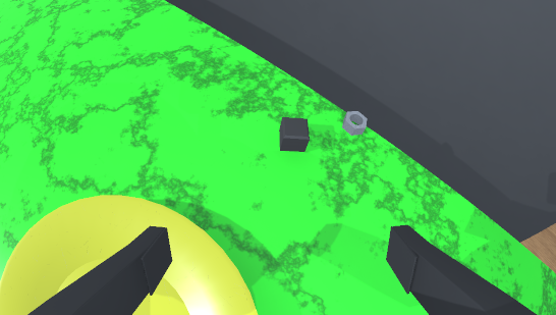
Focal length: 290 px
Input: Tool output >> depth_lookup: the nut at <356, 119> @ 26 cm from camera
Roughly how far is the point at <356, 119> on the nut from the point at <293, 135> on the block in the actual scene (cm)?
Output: 7.4 centimetres
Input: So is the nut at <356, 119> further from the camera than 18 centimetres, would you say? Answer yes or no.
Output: yes
